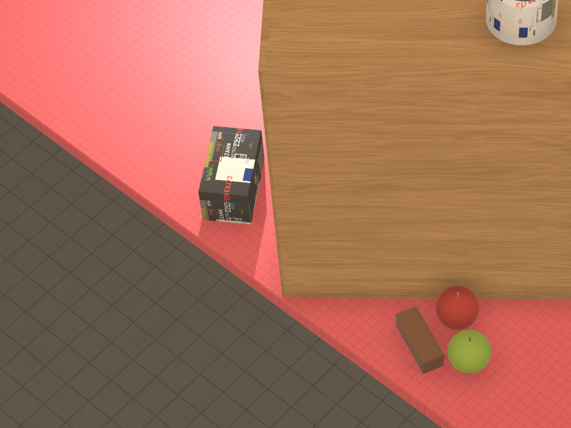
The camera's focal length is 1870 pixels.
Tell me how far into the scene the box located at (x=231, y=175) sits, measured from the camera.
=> about 2.75 m
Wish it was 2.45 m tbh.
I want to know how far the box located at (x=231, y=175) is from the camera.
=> about 2.75 m
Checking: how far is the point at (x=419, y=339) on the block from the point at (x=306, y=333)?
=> about 0.92 m
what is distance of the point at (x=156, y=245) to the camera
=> about 3.66 m
